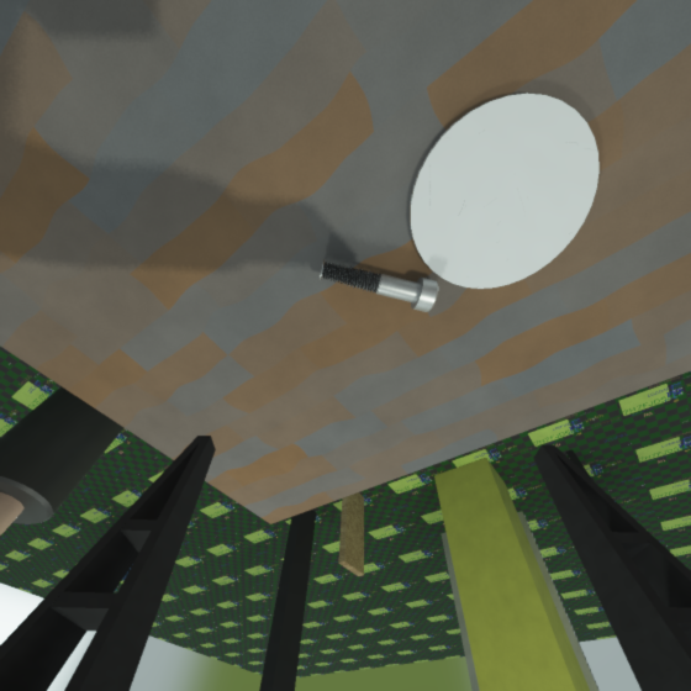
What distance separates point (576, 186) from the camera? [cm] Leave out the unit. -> 15.4
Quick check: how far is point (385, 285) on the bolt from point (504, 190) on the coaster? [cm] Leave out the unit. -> 7.3
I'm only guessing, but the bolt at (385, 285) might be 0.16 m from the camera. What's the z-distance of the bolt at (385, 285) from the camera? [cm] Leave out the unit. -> 17.5
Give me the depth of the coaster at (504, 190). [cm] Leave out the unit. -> 15.6
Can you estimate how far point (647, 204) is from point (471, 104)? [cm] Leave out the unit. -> 10.5
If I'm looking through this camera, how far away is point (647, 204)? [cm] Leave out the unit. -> 16
